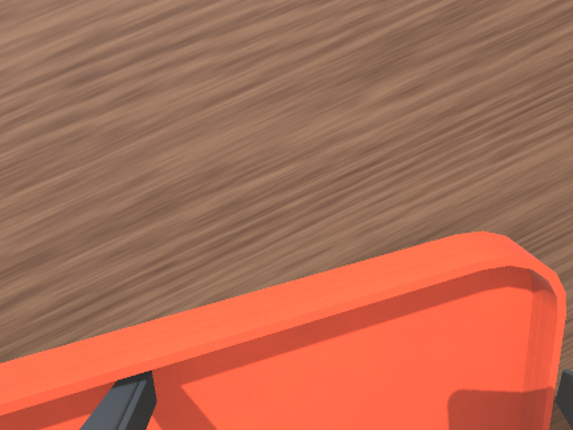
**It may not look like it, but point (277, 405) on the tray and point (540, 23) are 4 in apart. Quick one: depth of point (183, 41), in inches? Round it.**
3

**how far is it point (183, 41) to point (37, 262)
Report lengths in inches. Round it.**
2

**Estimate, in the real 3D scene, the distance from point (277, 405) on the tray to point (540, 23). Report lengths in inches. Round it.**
4

